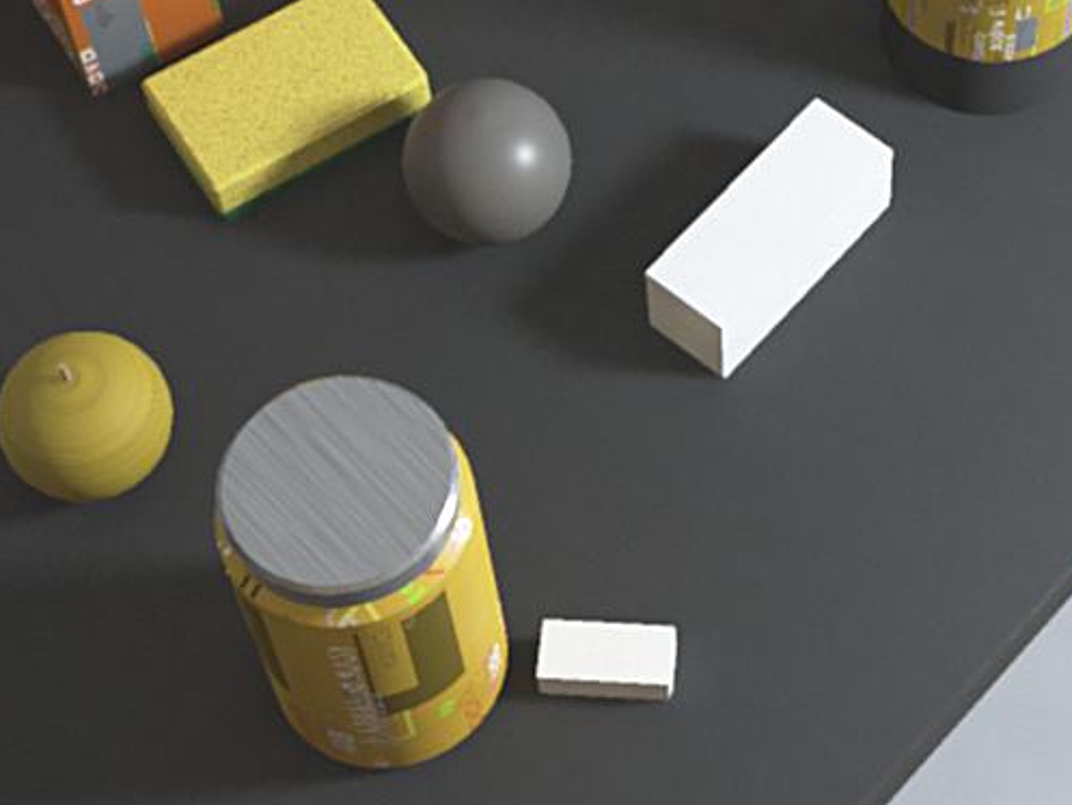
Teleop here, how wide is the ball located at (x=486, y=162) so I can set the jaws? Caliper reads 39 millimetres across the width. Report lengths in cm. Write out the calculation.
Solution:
Physical size ~ 3.9 cm (your figure)
There's nothing to calculate: the width is 3.9 cm.
